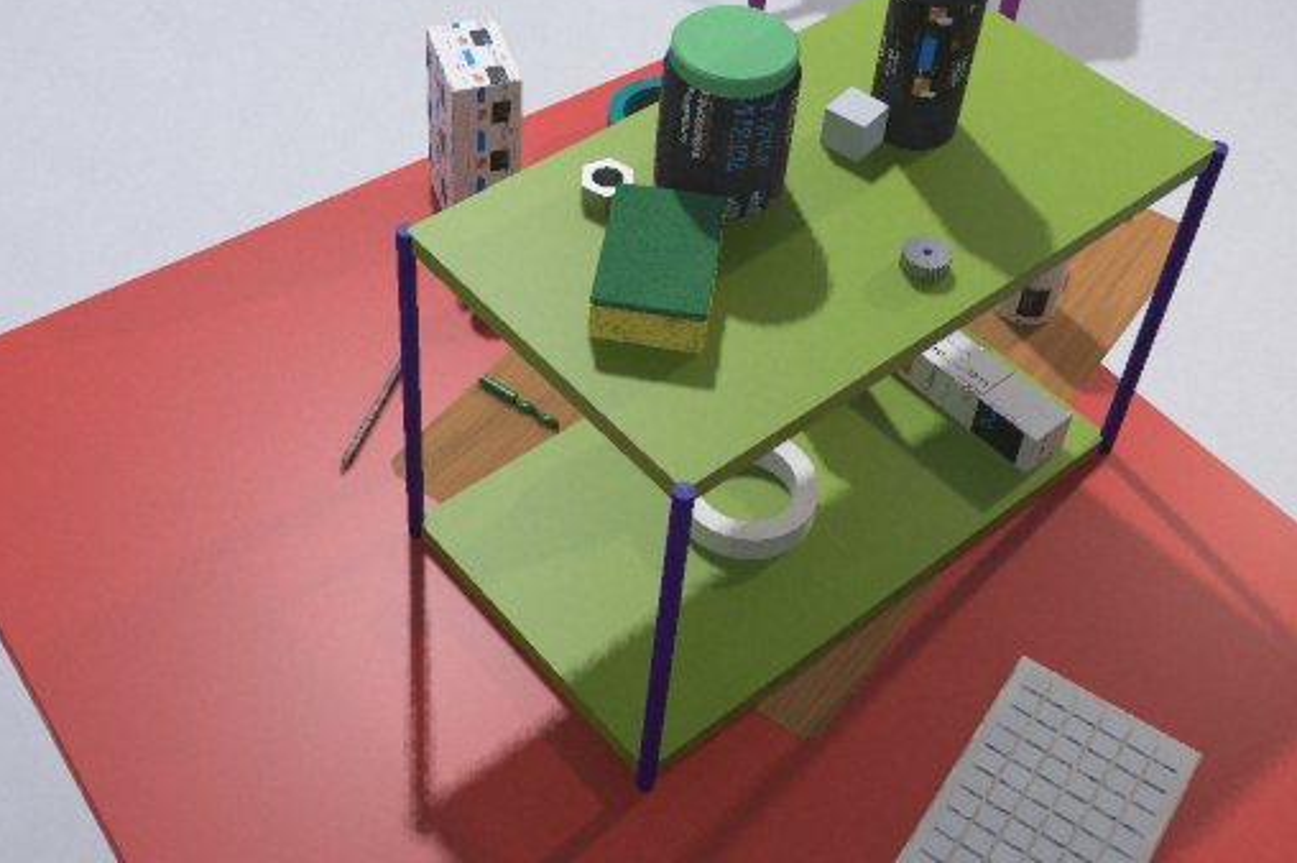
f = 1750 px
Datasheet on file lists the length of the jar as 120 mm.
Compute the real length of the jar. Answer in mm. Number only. 120
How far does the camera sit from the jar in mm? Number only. 1076
